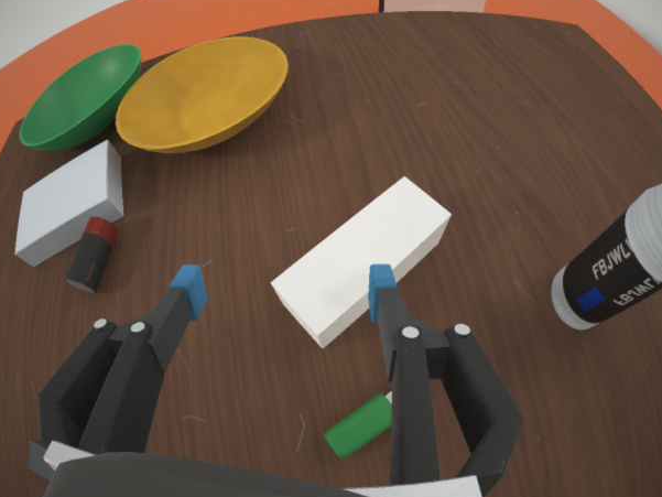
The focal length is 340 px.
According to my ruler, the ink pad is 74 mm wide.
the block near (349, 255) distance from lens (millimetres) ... 174
